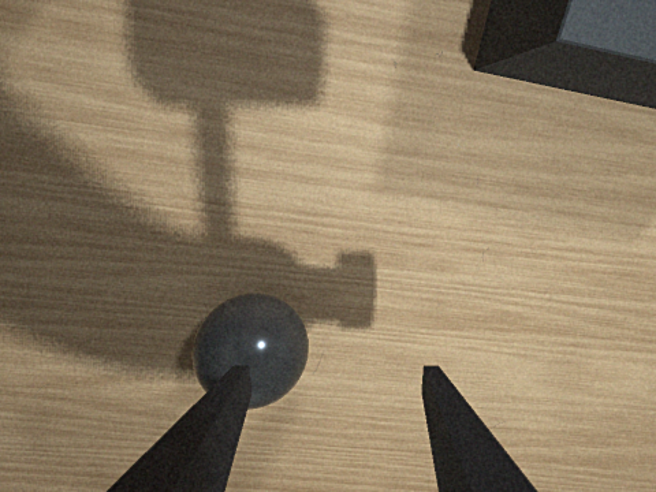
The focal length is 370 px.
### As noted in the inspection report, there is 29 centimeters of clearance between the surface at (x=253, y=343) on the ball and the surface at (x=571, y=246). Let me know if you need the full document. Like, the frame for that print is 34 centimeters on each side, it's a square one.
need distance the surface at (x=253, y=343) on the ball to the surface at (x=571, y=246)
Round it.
29 centimeters

